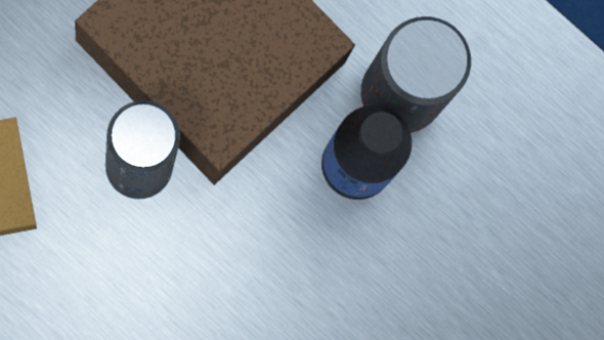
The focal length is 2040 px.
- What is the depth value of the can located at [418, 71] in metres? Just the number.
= 1.49
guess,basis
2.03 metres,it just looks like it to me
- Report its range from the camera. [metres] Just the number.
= 1.49
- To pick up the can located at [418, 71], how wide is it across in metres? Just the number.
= 0.06
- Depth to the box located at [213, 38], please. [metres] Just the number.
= 1.55
